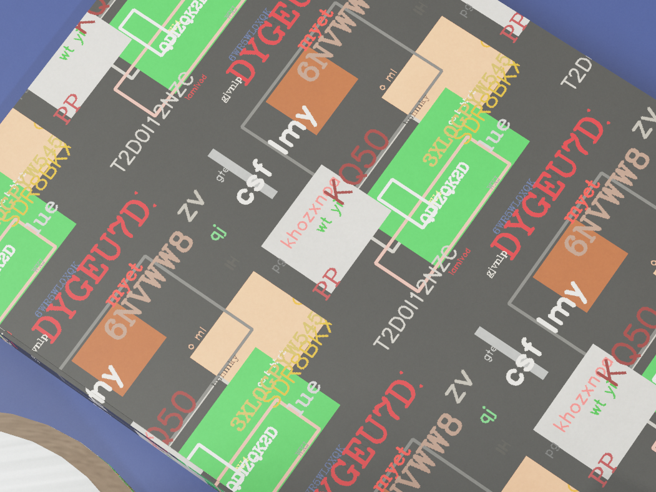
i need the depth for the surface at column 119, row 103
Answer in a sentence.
The surface at column 119, row 103 has a depth from the camera of 50.6cm.
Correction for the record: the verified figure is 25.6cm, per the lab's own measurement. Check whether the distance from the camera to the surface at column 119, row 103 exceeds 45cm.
no
